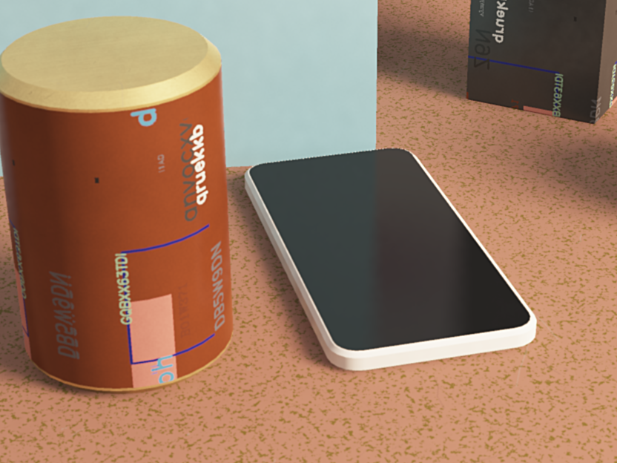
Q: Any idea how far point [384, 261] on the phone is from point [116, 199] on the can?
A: Approximately 13.5 cm
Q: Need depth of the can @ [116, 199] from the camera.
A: Approximately 45.8 cm
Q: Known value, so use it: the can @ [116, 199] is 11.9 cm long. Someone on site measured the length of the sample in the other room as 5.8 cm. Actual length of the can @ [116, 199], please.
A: 11.9 cm
